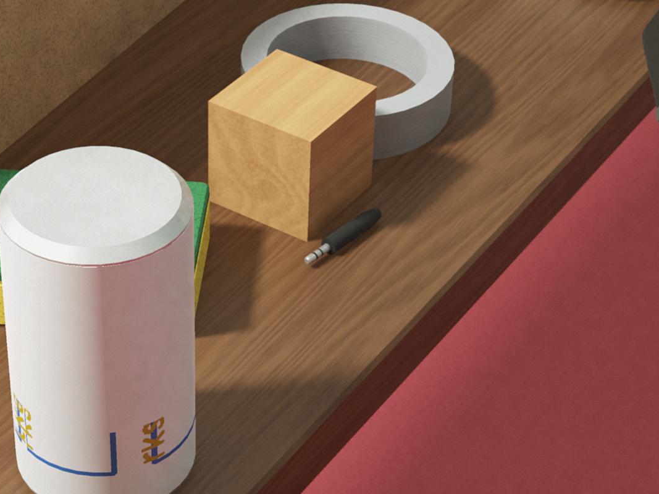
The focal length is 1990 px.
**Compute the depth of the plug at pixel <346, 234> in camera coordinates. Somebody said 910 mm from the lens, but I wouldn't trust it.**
848 mm

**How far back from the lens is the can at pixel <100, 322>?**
659 mm

